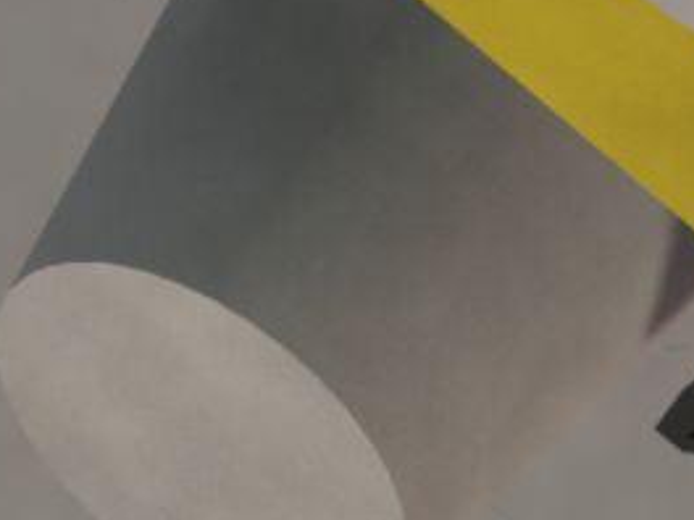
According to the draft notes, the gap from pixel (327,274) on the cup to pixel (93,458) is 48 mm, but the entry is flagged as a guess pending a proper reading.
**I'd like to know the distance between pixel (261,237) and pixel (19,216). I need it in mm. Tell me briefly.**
It's about 852 mm.

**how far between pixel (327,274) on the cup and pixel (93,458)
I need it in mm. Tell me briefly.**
Somewhere around 54 mm.

